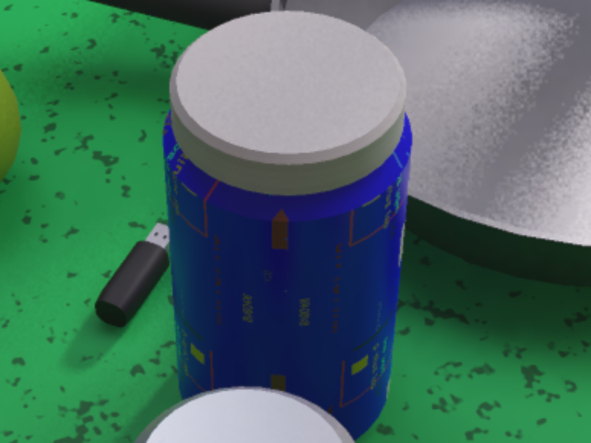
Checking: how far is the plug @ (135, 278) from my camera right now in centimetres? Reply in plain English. I'd say 52 centimeters.
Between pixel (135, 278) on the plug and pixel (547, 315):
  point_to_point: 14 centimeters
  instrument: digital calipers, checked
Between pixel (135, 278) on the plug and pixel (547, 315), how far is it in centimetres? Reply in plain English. You said it's 14 centimeters.
